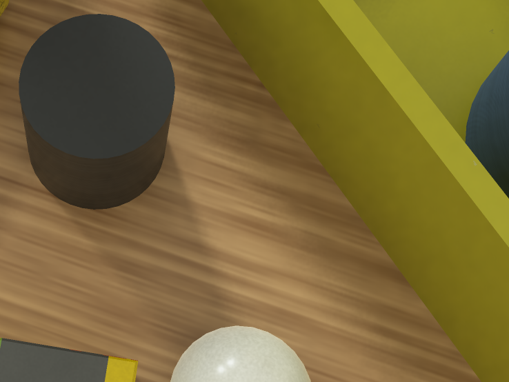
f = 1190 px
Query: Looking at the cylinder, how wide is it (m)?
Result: It measures about 0.041 m.
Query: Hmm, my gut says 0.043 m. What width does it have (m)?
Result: About 0.041 m.
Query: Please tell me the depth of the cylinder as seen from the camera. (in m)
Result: Its depth is about 0.327 m.
